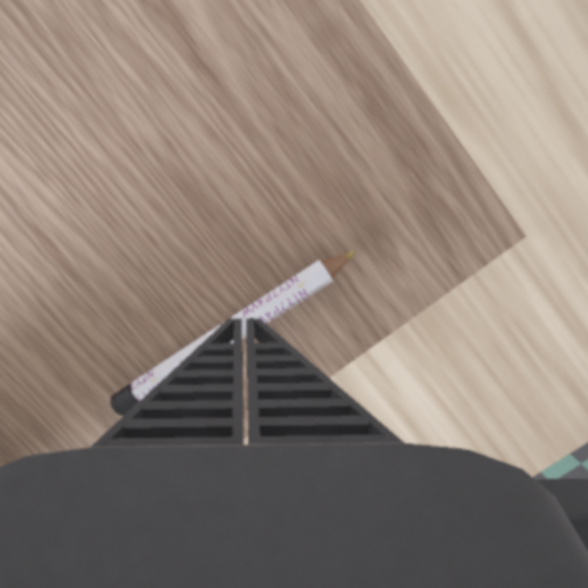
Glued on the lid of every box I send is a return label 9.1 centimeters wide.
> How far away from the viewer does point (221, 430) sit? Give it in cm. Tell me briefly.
Seen from the camera, point (221, 430) lies at a depth of 8.3 cm.
